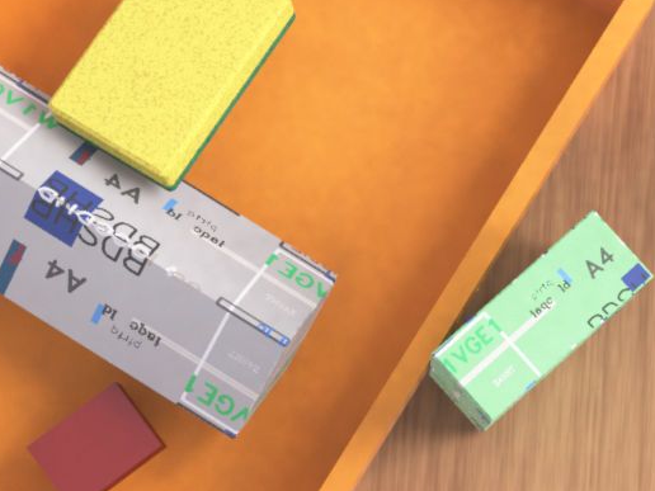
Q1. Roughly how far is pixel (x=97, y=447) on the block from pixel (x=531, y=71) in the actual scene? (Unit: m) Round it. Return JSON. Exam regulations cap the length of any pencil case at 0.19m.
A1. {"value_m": 0.3}

